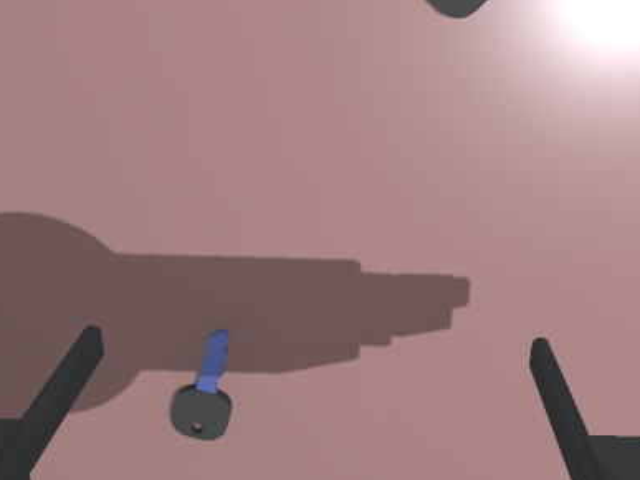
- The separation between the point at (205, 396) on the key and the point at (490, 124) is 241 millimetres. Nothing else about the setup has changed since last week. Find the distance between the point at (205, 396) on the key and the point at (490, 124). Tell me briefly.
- It's 241 millimetres, as stated.
